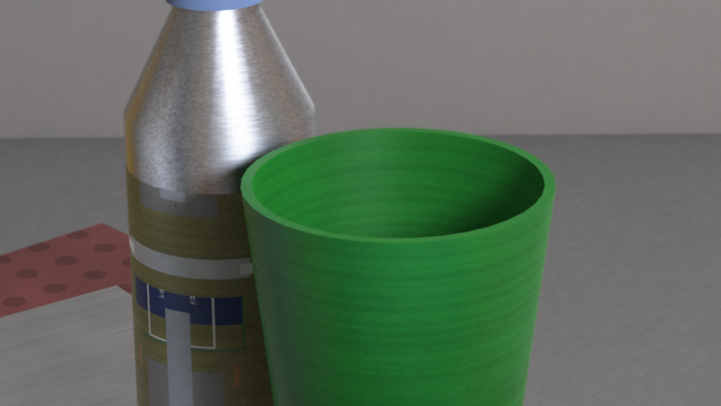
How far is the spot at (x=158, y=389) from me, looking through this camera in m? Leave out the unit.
0.717

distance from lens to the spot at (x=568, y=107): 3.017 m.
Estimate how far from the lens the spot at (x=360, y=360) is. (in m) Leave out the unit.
0.625

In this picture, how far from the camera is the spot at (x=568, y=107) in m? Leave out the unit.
3.017

